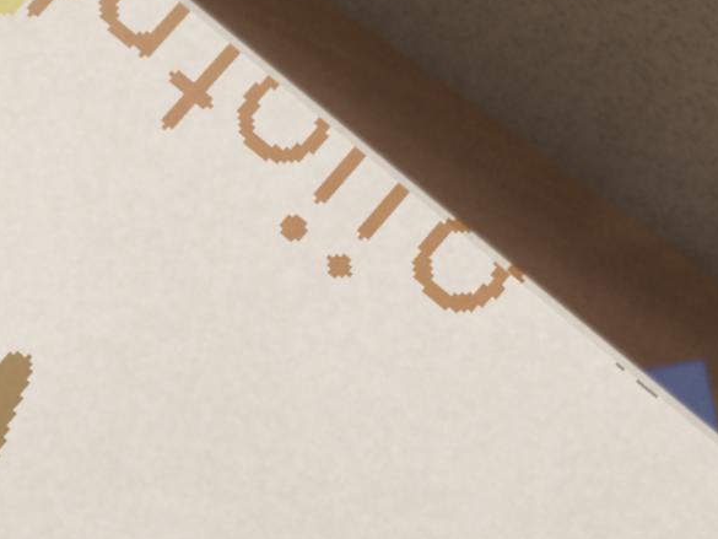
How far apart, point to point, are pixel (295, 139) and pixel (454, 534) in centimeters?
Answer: ~3 cm
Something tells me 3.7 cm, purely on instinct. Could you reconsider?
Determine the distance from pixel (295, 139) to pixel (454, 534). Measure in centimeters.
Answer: It comes to 3 cm.
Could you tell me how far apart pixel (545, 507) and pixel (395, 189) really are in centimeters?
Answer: I get 2.4 cm.
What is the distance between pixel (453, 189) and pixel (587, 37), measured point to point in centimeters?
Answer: approx 5.5 cm
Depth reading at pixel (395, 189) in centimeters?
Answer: 14.3 cm.
